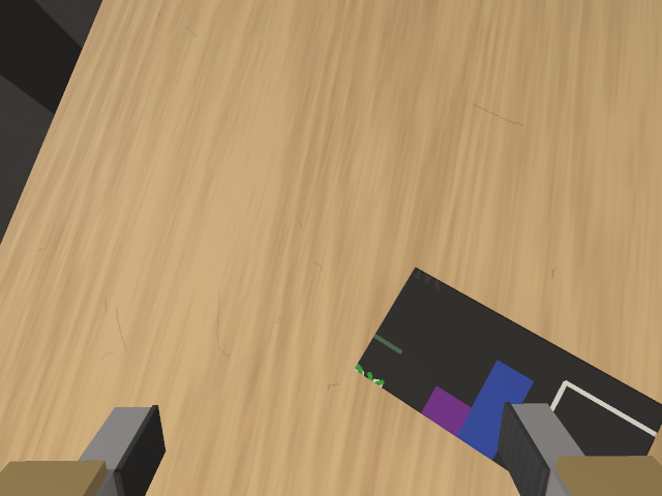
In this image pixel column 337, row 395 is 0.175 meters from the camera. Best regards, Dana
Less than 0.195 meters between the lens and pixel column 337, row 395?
yes
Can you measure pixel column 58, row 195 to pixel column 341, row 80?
0.16 meters
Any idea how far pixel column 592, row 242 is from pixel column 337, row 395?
0.122 meters
